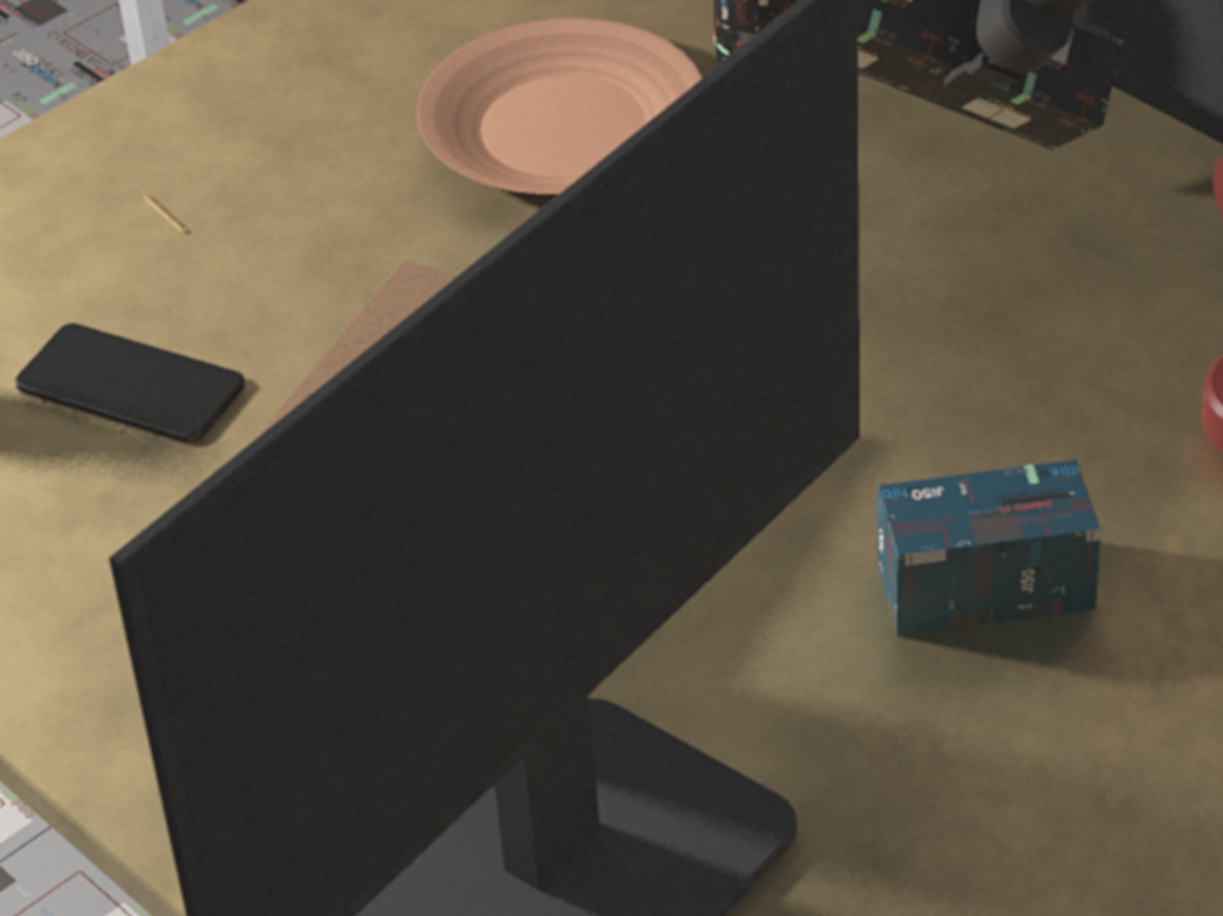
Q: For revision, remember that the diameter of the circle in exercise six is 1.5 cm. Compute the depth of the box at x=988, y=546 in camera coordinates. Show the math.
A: True size: about 9.1 cm
Endpoints: (979, 471), (999, 622)
Size in the image = sqrt((999 - 979)^2 + (622 - 471)^2) = 152 px
Focal length: about 3350 px
Distance from the camera = focal length * true size / size in the image = 3350 * 9.1 / 152 = 200.6 cm
